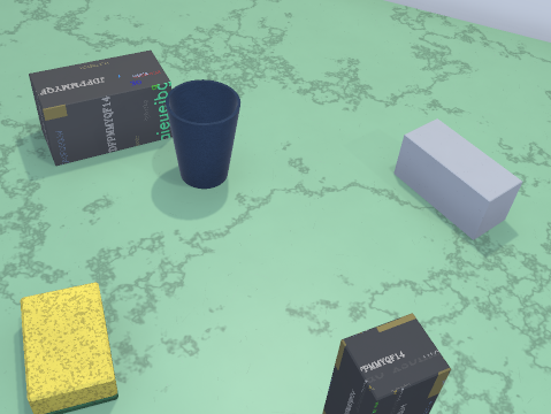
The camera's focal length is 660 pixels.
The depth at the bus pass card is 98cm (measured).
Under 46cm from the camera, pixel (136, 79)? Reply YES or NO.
NO
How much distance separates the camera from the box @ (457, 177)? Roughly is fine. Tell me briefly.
61cm.
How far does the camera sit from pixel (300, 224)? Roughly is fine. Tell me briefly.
63cm.
